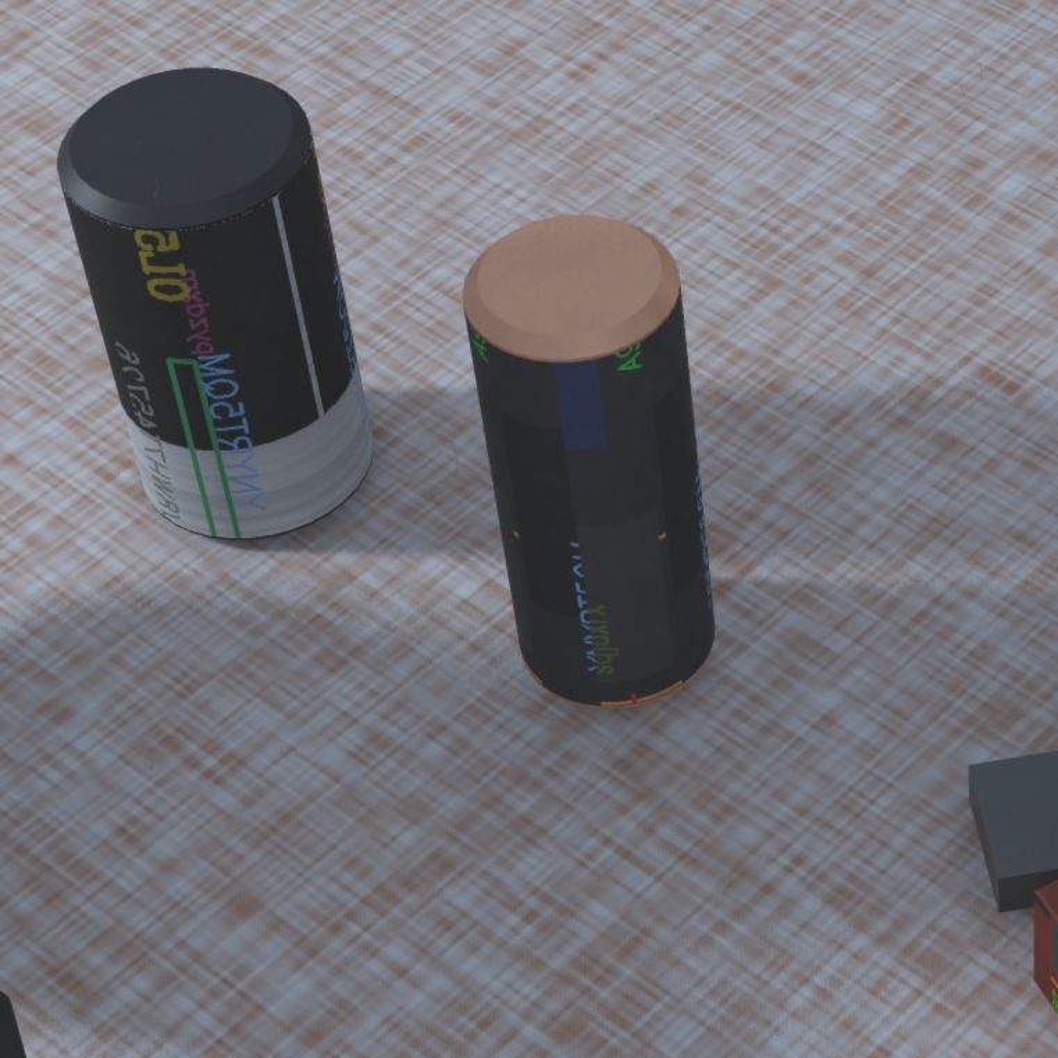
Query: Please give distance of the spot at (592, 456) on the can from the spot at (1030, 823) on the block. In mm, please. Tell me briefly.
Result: I get 144 mm.
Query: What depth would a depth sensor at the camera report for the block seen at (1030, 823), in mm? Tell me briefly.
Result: 823 mm, roughly.
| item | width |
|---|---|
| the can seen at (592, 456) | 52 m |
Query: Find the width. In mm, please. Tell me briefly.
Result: About 52 mm, going by the photo. Is 52 m a typo?
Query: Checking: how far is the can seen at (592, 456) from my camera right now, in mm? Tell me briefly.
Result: Estimated at 798 mm.
